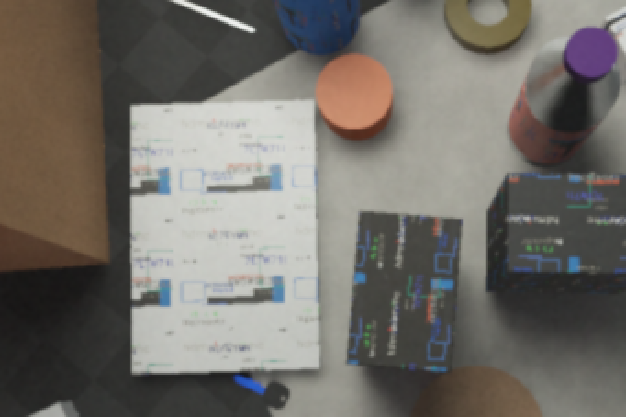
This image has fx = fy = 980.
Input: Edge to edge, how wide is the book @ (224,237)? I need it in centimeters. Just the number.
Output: 13.7
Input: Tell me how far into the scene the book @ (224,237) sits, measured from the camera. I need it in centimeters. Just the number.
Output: 72.8
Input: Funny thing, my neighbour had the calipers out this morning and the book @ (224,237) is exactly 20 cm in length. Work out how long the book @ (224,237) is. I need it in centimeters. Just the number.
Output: 20
